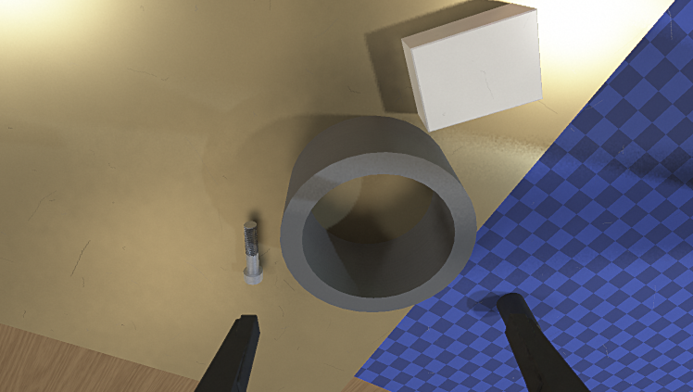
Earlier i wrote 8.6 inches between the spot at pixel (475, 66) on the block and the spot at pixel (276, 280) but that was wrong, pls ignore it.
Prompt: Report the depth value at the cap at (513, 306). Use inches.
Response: 10.8 inches

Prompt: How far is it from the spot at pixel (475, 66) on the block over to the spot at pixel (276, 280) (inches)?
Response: 7.2 inches

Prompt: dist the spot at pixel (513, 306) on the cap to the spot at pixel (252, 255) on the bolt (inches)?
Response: 7.1 inches

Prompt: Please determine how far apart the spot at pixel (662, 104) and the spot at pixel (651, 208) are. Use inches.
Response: 2.8 inches

